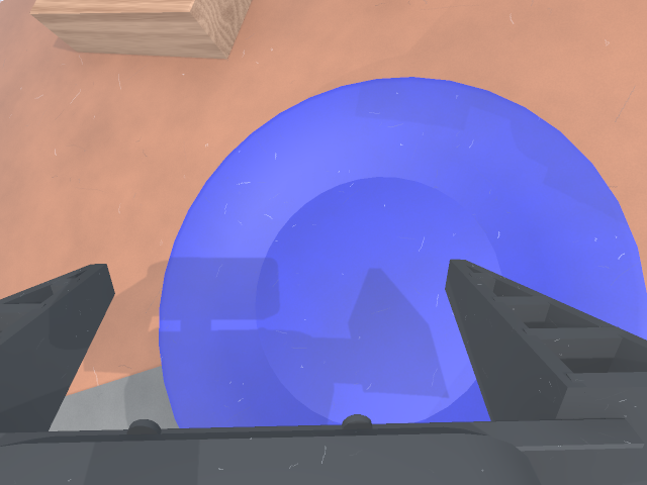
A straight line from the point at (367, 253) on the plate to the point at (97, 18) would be 10.5 inches long.
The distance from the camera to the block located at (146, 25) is 11.6 inches.
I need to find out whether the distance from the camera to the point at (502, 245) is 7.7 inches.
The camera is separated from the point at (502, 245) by 7.6 inches.
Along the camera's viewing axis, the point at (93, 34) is 13.1 inches out.
